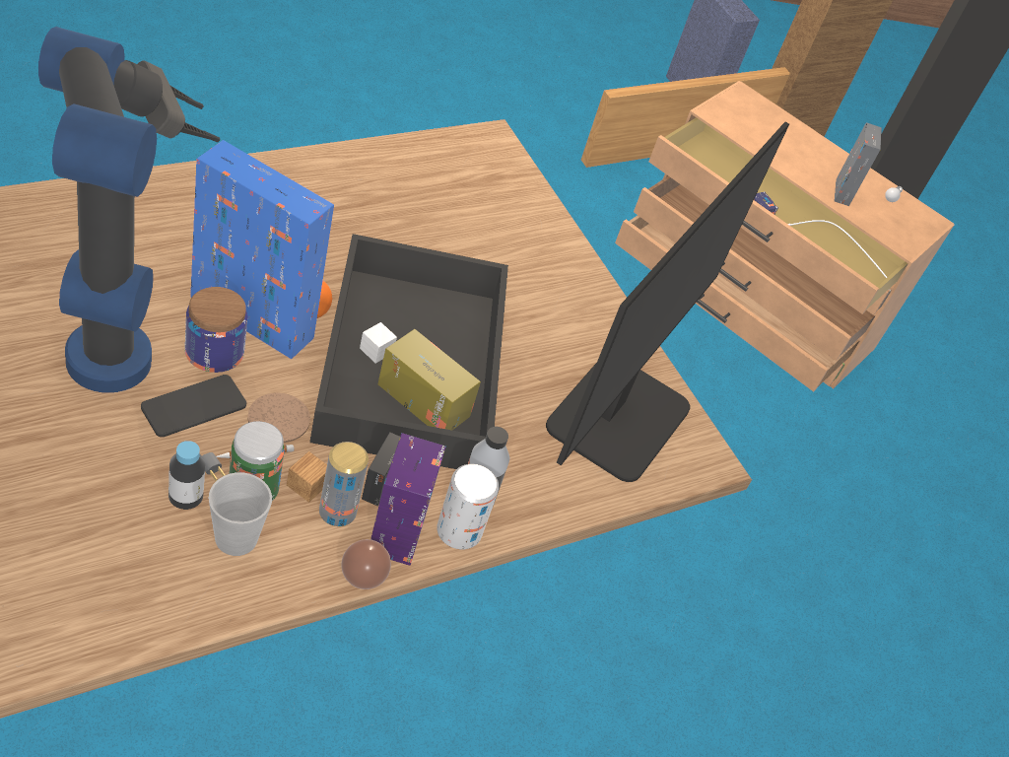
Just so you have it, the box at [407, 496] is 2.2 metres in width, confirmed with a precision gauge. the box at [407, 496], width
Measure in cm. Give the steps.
2.2 metres can't be right, so I'll go by the picture.
Depth ≈ 165.2 cm
Endpoints: (382, 492), (428, 505)
Size in the image = √((428 - 382)² + (505 - 492)²) = 48 px
Focal length ≈ 1270 px
Real size = depth × size in the image / focal length = 165.2 × 48 / 1270 = 6.2 cm
